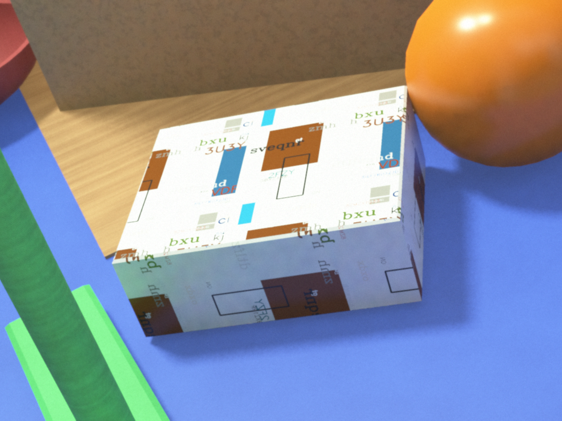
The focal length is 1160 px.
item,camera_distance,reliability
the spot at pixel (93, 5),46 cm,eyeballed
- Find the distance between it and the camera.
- around 46.4 cm
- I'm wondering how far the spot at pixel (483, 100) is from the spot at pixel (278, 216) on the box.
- around 7.1 cm
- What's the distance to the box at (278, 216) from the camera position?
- around 33.7 cm
